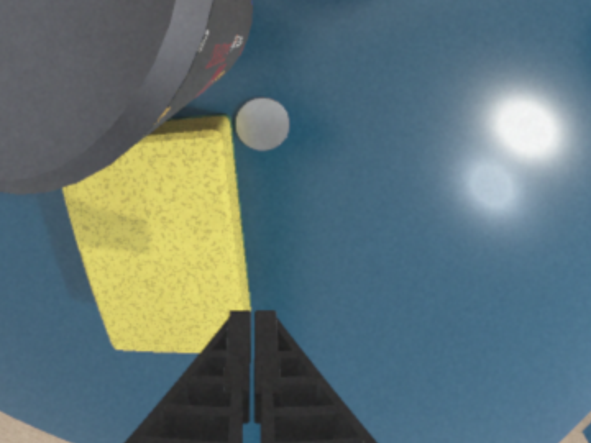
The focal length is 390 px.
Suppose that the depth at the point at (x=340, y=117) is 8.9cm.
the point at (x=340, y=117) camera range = 8.9cm
